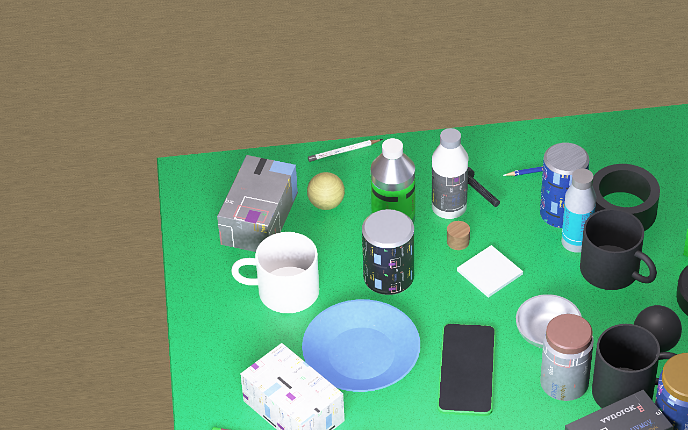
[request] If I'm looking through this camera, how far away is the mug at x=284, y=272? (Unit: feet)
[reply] Roughly 8.8 ft.
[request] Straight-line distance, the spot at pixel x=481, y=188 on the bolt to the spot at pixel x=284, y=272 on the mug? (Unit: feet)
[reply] Roughly 1.1 ft.
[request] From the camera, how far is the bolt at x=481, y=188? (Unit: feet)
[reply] Roughly 9.1 ft.
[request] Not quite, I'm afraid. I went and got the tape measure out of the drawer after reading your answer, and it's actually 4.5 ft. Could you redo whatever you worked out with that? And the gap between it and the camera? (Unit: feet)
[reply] 4.5 ft.
